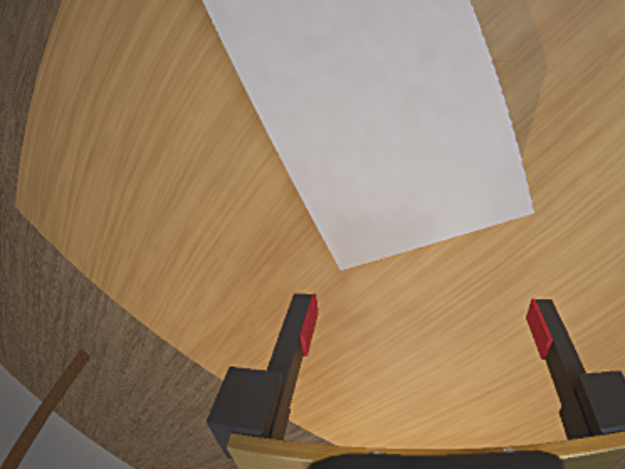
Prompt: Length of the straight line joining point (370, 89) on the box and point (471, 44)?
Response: 6.3 centimetres.

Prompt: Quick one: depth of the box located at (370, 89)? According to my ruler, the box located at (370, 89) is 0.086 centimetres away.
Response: Roughly 20.3 centimetres. The 0.086 centimetres figure must have the wrong number or unit.

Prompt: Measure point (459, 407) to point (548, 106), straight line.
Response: 36.3 centimetres.

